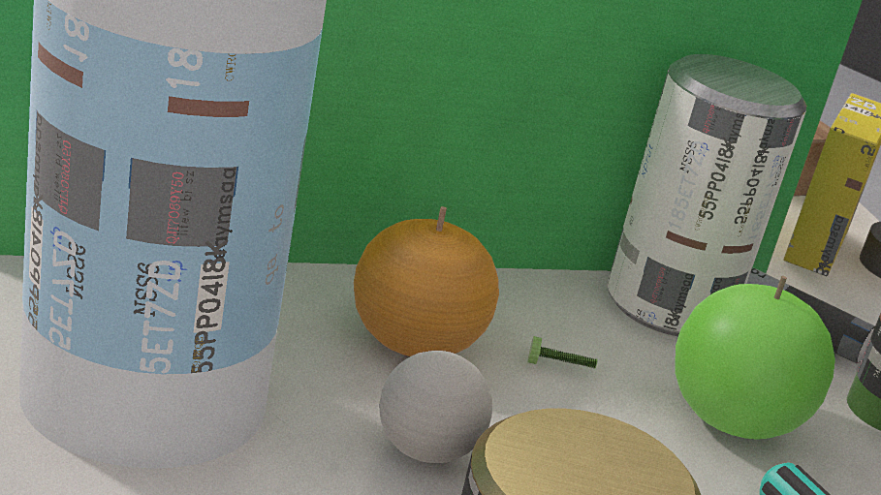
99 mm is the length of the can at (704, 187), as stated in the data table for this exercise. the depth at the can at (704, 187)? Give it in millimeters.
464 mm
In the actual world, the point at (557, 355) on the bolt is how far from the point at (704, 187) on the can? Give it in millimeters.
76 mm
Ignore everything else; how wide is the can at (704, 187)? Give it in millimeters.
48 mm
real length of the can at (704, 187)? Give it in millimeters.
99 mm
